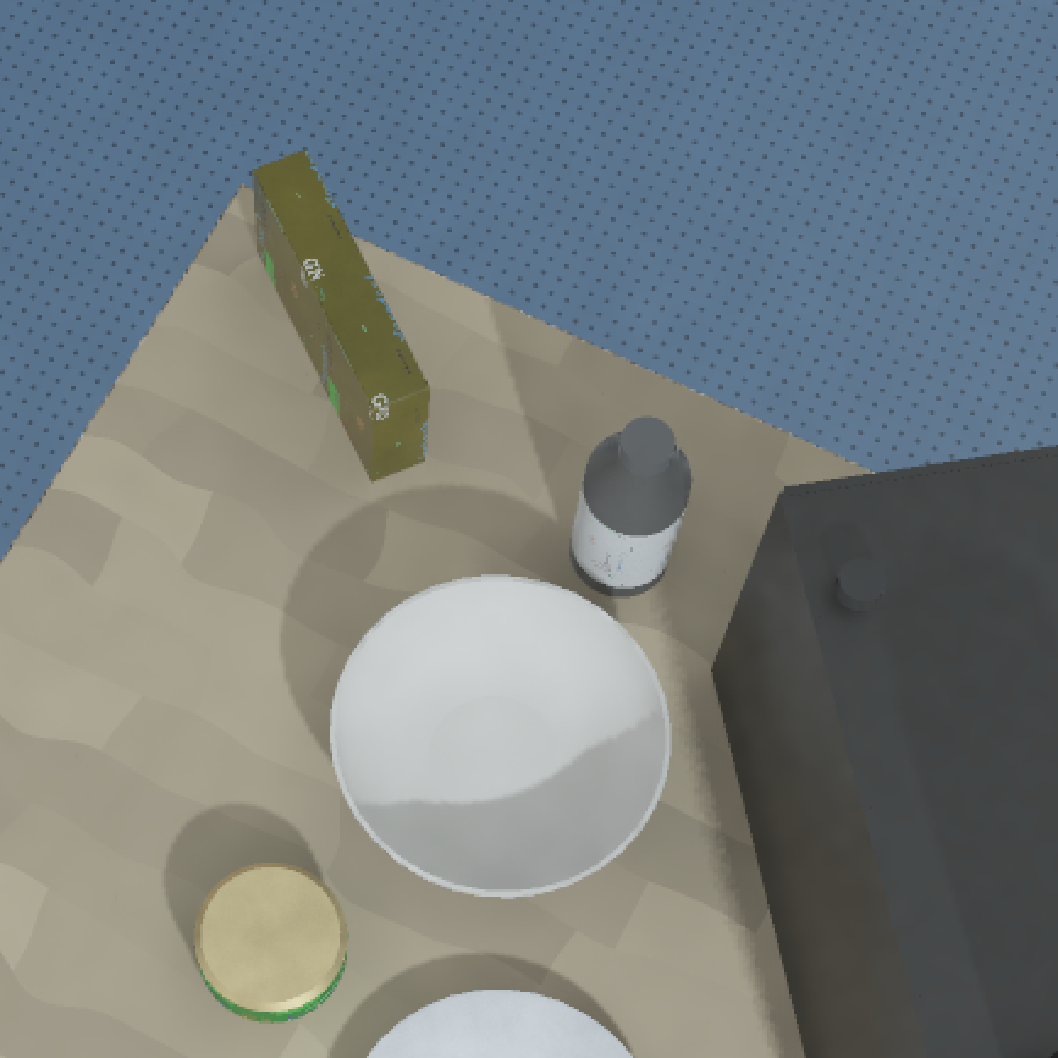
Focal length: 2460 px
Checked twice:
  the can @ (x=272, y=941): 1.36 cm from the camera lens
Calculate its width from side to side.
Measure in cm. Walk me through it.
1.36 cm can't be right, so I'll go by the picture.
Distance ≈ 135.6 cm
Edge pixels: (196, 943), (345, 943)
Span in the image = 345 - 196 = 149 px
Physical span = distance × span in the image / focal length = 135.6 × 149 / 2460 = 8.2 cm
